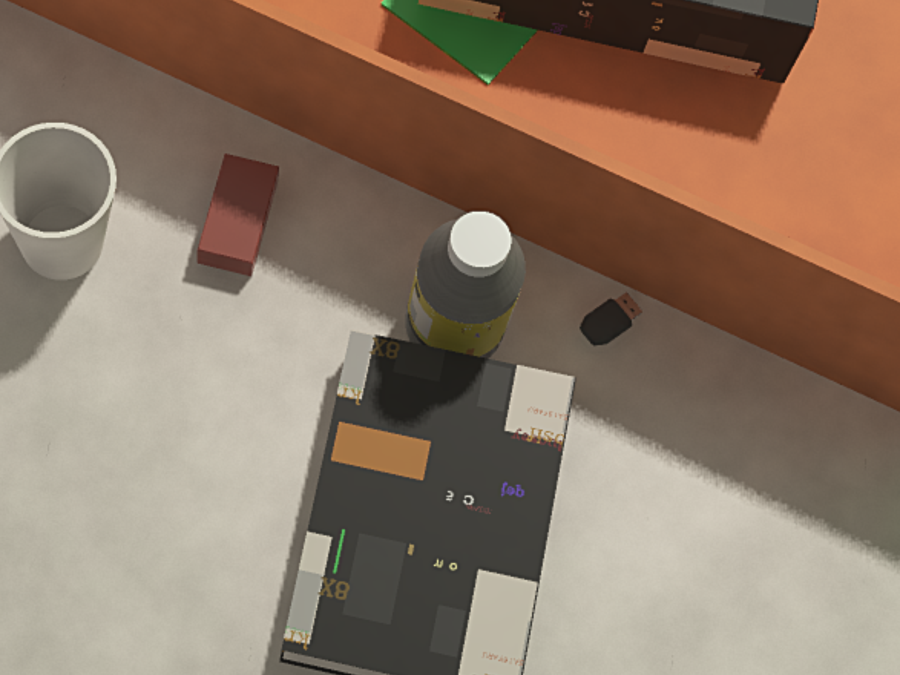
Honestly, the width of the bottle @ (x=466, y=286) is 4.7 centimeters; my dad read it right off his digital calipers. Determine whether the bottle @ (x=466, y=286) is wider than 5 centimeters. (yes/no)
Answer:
no
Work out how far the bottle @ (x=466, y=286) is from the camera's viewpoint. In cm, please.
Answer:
approx. 103.4 centimeters
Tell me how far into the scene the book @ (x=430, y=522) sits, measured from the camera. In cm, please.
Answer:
approx. 106 centimeters
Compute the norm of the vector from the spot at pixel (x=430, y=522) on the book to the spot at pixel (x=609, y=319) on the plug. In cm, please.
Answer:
approx. 14.4 centimeters
